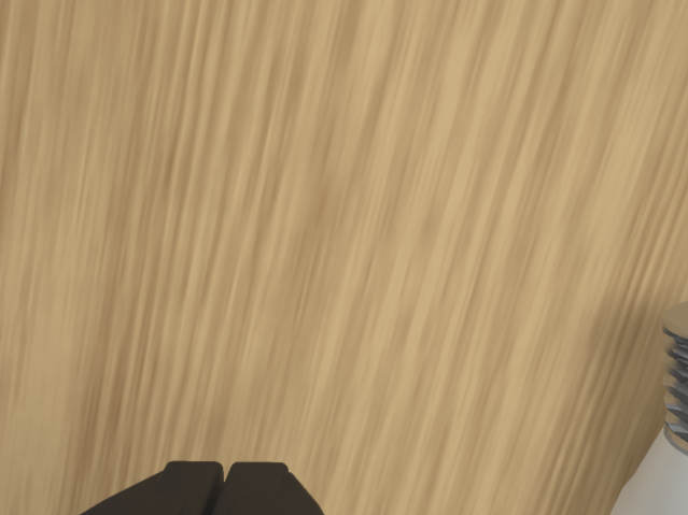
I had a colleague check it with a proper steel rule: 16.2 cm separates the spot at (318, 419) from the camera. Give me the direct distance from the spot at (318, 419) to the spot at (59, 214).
I get 8.1 cm.
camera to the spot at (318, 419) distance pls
16.2 cm from the camera.
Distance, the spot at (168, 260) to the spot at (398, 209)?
I get 5.7 cm.
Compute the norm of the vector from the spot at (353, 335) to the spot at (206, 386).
It comes to 4 cm.
